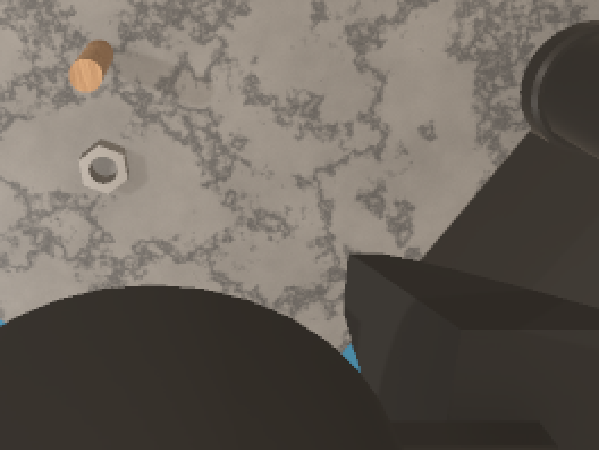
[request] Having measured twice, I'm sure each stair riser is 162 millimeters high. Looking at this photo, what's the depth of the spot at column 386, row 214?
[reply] Looks like 560 millimeters.
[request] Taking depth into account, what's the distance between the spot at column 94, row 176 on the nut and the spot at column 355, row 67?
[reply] Just about 200 millimeters.
